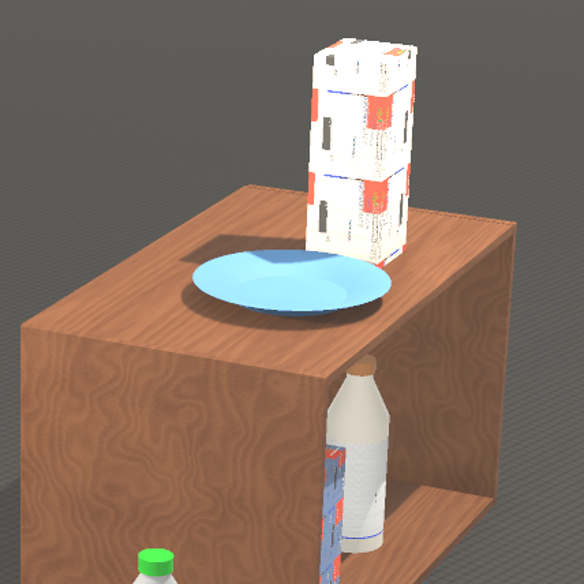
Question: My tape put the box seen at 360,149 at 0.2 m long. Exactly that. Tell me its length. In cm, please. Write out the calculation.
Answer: Real span = 20.0 cm (your figure)
No estimate is needed, so the answer is 20.0 cm.
